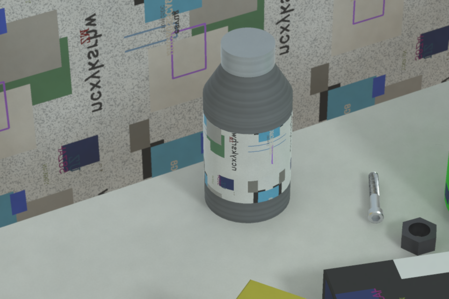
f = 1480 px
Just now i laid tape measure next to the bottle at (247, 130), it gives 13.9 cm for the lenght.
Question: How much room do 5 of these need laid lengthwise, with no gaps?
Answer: 69.5 cm

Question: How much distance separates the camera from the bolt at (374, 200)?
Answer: 103.8 cm

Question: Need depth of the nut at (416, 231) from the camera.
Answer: 101.9 cm

